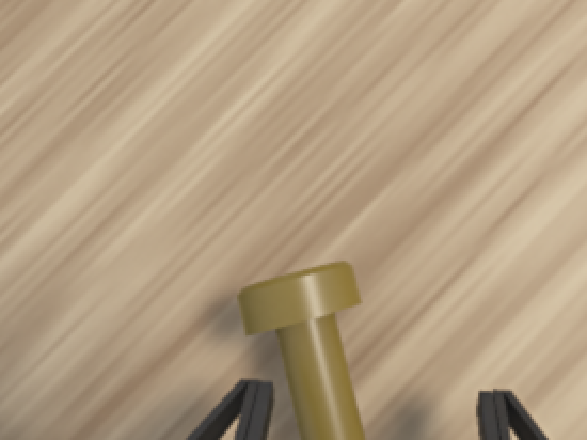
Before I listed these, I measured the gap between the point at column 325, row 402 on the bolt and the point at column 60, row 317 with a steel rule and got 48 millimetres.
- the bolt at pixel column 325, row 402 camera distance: 85 millimetres
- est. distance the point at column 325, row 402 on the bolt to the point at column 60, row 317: 48 millimetres
